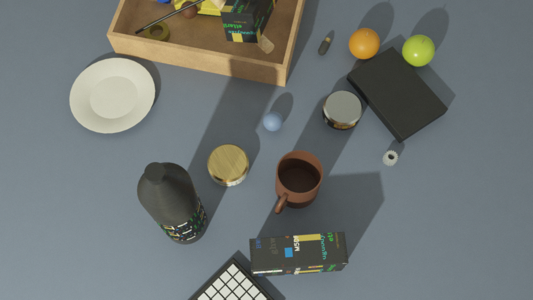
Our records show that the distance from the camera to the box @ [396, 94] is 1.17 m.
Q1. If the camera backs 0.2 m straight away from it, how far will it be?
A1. 1.37 m

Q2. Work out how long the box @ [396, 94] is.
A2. 0.206 m

